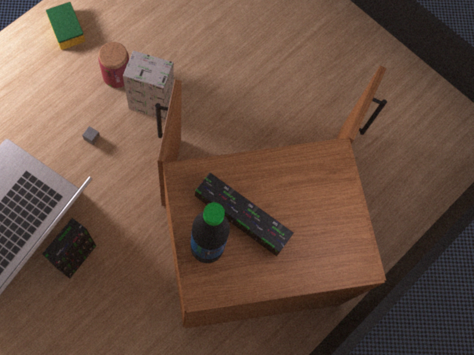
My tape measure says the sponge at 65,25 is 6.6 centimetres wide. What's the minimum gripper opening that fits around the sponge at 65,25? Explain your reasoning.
Physical span = 6.6 cm (your figure)
No estimate is needed, so the answer is 6.6 cm.
